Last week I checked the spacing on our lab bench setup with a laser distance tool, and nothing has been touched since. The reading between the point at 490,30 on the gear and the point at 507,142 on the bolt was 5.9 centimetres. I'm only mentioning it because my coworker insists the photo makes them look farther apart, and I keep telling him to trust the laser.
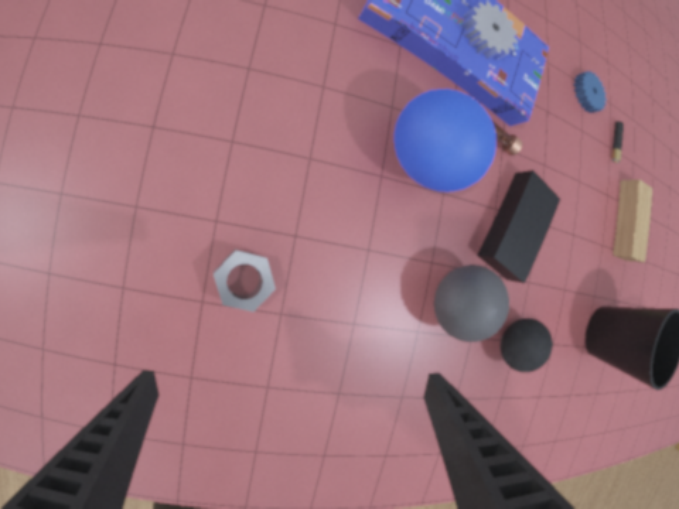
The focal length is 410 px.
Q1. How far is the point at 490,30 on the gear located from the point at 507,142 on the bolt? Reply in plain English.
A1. Straight-line distance, the point at 490,30 on the gear to the point at 507,142 on the bolt: 5.9 centimetres.

